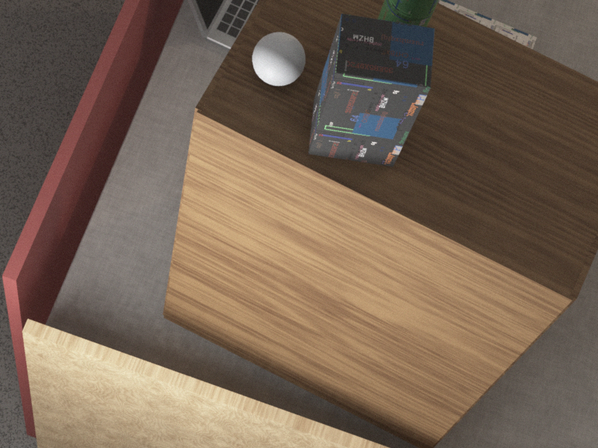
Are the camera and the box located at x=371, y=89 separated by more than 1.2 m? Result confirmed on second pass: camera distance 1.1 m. No.
